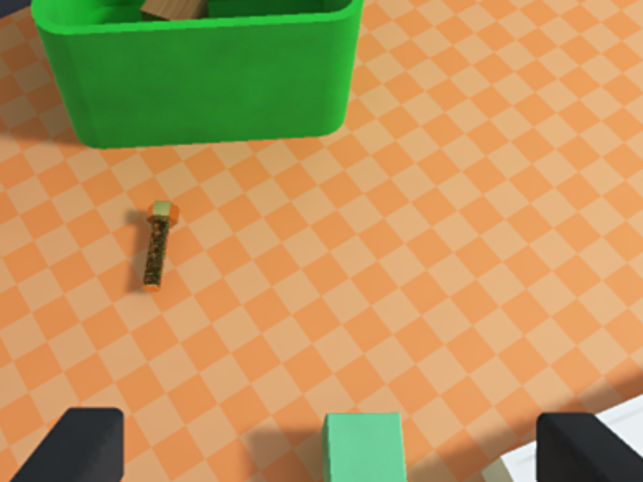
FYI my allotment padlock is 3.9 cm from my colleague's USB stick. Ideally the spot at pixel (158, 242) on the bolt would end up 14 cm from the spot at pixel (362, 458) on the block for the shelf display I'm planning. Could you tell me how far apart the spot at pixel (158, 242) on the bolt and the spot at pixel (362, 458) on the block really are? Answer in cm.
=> 12.6
